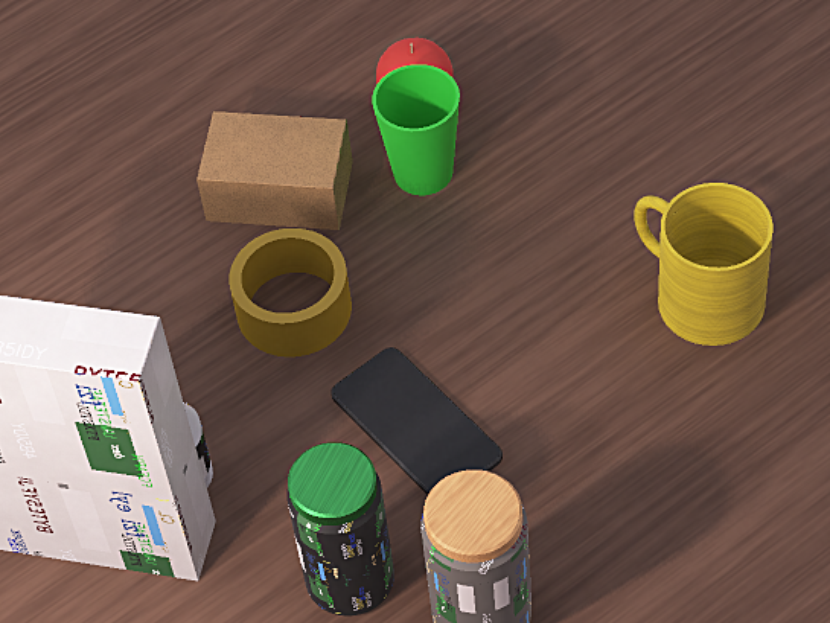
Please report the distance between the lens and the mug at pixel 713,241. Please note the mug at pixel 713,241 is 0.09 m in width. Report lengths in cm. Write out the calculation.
Actual size = 9.0 cm (as stated)
Endpoints: (659, 276), (769, 251)
Size in pixels = √((769 − 659)² + (276 − 251)²) = 113 px
Focal length ≈ 2310 px
Depth = focal length × actual size ÷ size in pixels = 2310 × 9.0 ÷ 113 = 184.0 cm
